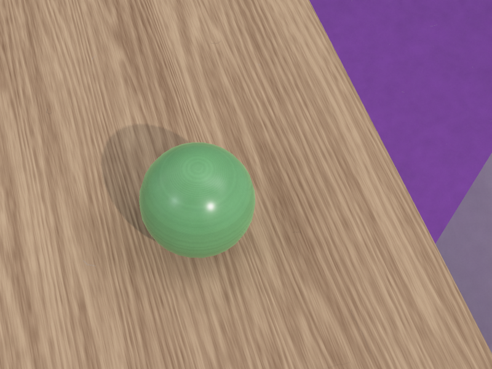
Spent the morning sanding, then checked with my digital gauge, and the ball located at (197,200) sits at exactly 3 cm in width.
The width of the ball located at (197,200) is 3 cm.
